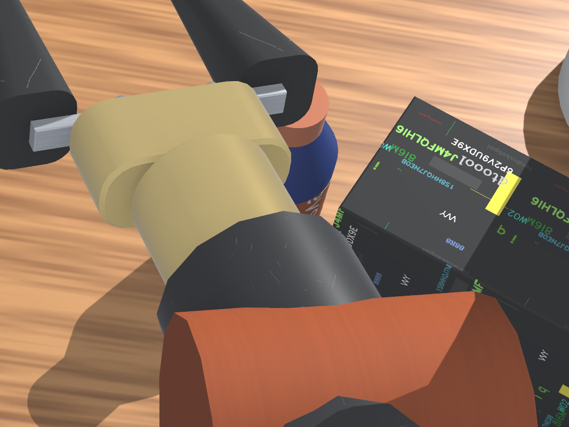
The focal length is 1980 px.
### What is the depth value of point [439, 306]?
~597 mm.

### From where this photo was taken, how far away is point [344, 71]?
~967 mm.

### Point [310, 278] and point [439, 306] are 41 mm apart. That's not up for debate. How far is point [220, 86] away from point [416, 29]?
~306 mm.

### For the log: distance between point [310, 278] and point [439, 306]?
41 mm.

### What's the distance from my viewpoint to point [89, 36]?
~947 mm.

